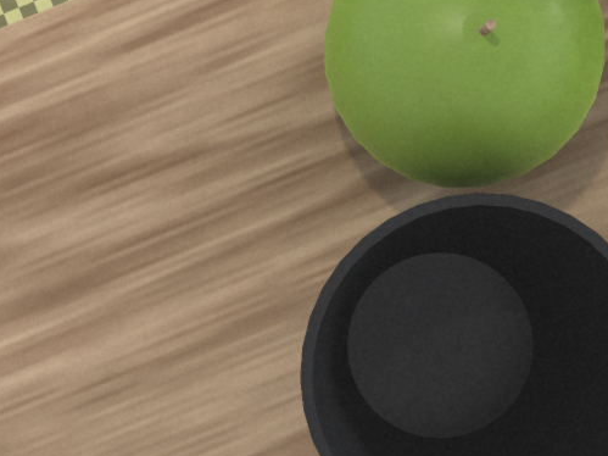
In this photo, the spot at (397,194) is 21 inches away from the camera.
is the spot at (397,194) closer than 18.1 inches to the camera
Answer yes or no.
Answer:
no
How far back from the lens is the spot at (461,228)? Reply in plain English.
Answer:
The depth of the spot at (461,228) is 18.5 inches.
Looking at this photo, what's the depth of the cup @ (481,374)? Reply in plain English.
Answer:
Along the camera's viewing axis, the cup @ (481,374) is 20.8 inches out.
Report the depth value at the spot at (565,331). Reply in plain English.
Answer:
The z-distance from the camera to the spot at (565,331) is 19.5 inches.
